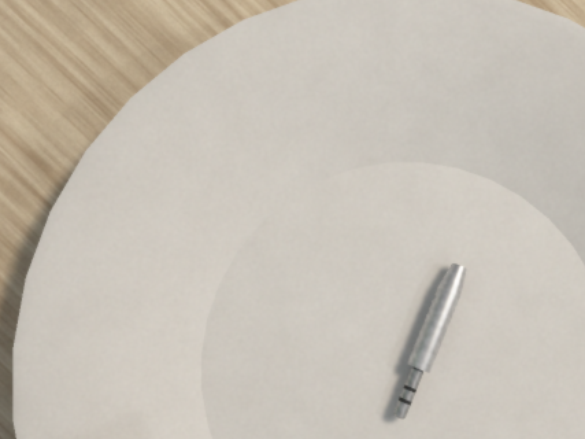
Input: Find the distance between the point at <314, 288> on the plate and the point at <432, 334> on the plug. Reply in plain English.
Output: Looks like 1.3 inches.
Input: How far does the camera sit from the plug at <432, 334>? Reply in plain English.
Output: It's 7.2 inches away.
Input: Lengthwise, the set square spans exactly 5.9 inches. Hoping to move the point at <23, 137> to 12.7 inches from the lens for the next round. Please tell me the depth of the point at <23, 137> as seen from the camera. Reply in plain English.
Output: It's roughly 8.1 inches from the lens.
